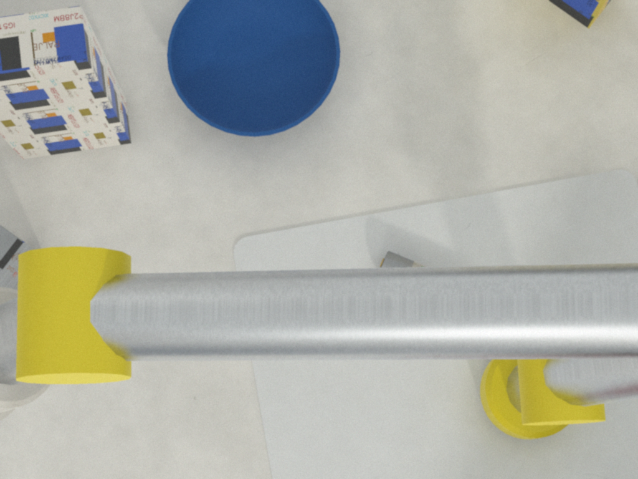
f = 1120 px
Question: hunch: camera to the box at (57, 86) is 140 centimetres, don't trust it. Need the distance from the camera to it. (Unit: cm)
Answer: 76.1 cm

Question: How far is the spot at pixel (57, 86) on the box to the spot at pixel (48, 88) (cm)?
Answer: 0.6 cm

